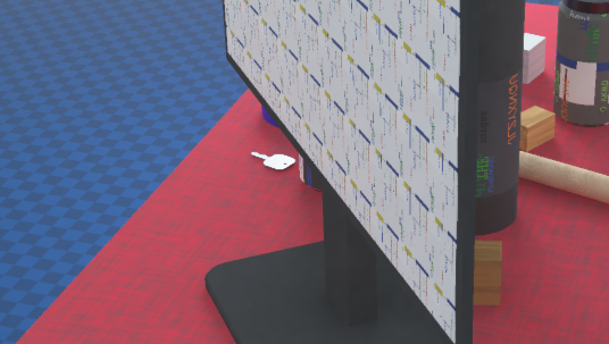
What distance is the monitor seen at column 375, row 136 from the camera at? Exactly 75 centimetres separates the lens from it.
75 centimetres

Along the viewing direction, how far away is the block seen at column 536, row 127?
108.7 centimetres

